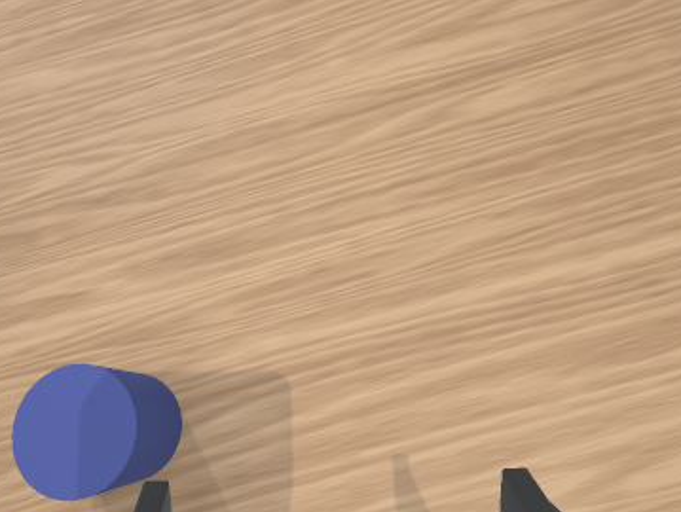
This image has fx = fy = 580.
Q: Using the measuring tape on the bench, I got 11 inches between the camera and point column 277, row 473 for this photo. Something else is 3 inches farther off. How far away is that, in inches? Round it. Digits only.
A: 14
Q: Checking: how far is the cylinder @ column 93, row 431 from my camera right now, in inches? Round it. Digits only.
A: 9
